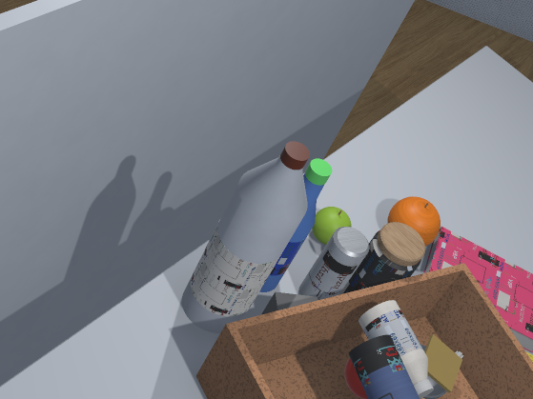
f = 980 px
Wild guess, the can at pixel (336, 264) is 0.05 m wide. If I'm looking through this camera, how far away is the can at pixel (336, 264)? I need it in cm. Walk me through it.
Actual size ≈ 5.0 cm
Endpoints: (319, 256), (351, 276)
Size in pixels = √((351 − 319)² + (276 − 256)²) = 38 px
Distance from the camera = focal length × actual size / size in pixels = 980 × 5.0 / 38 = 128.9 cm
